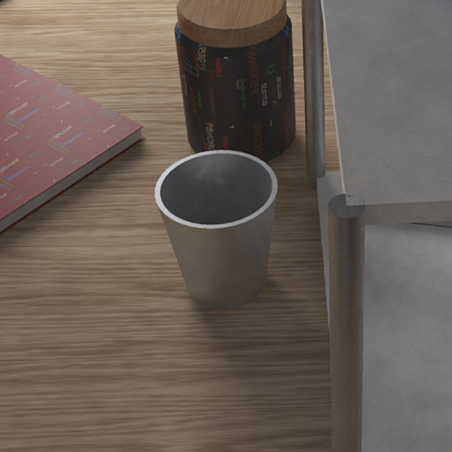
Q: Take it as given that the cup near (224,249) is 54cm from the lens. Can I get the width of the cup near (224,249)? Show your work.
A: Depth ≈ 54.0 cm (from the question)
Opposite edges: (172, 246), (274, 210)
Size in the image = √((274 − 172)² + (246 − 210)²) = 108 px
Focal length ≈ 1010 px
True size = depth × size in the image ÷ focal length = 54.0 × 108 ÷ 1010 = 5.8 cm
